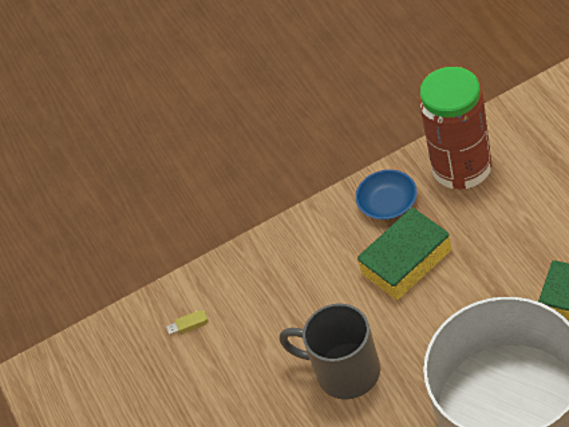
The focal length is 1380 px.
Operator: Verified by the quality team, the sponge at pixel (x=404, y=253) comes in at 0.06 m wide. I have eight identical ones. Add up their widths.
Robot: It works out to 0.48 m.
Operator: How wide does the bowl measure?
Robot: 0.07 m
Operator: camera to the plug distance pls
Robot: 1.42 m.
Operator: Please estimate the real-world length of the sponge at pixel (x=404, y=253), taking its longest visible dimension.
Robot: 0.09 m.
